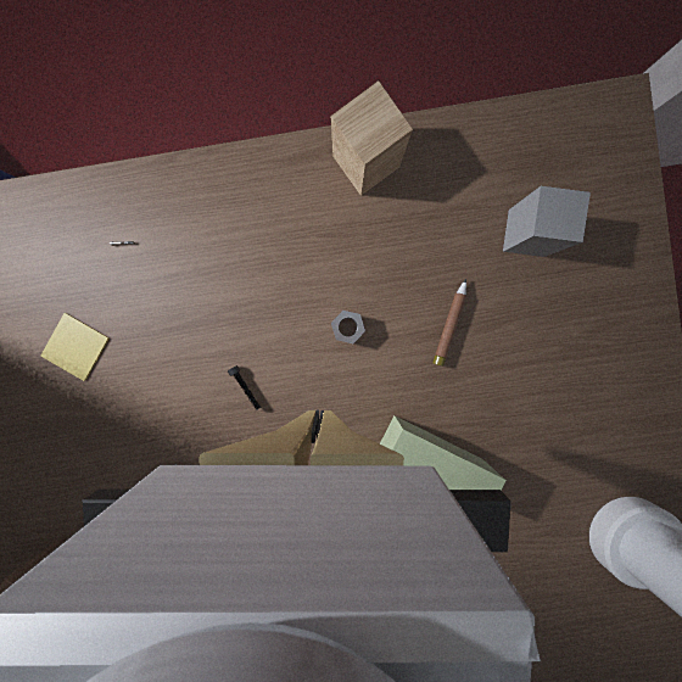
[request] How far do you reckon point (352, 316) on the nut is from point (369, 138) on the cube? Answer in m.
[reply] 0.161 meters
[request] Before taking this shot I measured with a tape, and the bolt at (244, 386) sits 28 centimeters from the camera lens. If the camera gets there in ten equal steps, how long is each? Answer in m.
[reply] 0.028 meters
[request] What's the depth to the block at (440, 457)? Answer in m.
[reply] 0.246 meters
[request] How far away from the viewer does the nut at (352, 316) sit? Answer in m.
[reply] 0.269 meters
